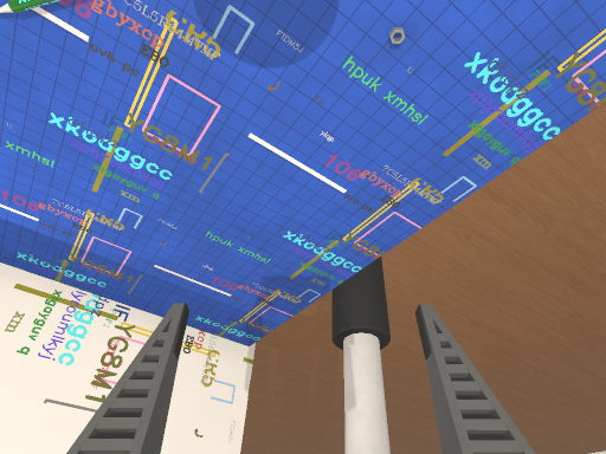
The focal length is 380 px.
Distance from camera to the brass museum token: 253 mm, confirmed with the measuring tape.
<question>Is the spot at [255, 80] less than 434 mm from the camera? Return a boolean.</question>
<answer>true</answer>
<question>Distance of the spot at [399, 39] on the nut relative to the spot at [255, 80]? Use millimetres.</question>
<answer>That's roughly 115 mm.</answer>
